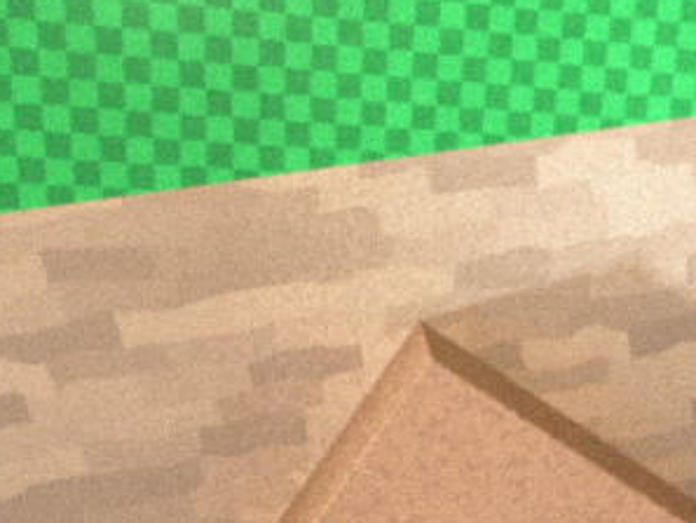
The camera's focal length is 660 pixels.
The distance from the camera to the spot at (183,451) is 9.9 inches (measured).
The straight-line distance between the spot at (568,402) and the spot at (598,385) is 0.5 inches.
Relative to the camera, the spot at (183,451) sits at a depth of 9.9 inches.
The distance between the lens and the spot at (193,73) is 9.2 inches.
